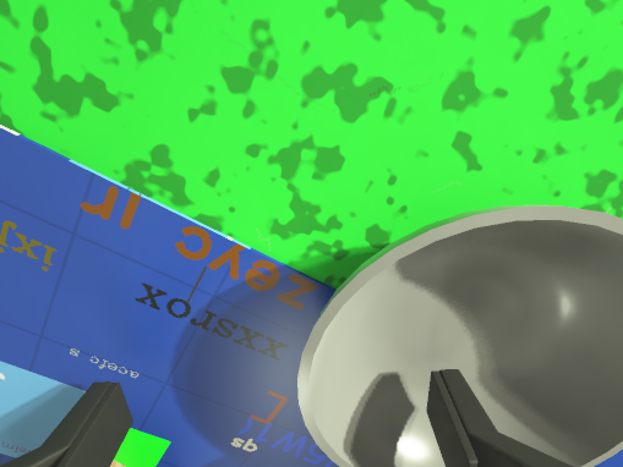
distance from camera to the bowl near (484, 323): 11.3 cm
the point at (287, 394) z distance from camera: 13.3 cm
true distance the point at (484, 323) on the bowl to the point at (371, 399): 4.5 cm
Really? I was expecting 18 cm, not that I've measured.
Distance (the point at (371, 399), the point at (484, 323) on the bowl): 4.5 cm
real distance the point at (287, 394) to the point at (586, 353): 10.1 cm
